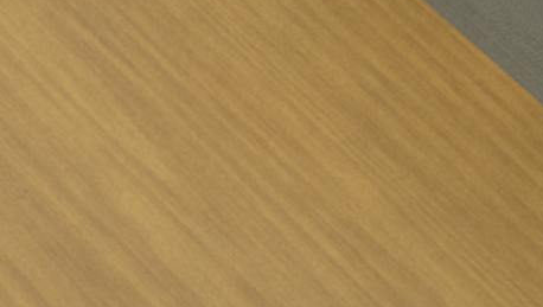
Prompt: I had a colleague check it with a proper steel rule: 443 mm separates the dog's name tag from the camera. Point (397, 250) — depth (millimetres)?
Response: 231 mm

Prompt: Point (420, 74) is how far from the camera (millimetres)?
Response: 270 mm

